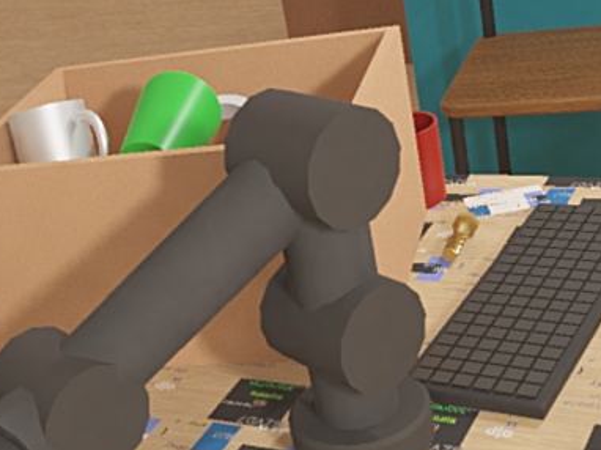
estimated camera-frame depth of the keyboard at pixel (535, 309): 1085 mm.
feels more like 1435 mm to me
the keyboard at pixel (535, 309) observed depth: 1085 mm.
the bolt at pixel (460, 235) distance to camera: 1235 mm.
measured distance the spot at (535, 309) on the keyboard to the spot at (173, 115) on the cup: 384 mm.
